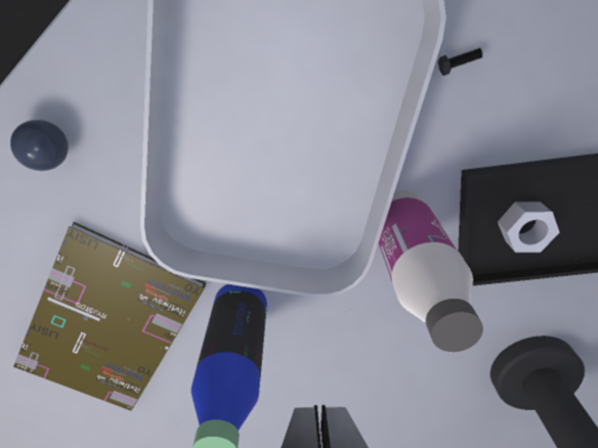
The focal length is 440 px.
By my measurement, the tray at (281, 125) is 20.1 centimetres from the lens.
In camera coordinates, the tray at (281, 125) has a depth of 20.1 centimetres.
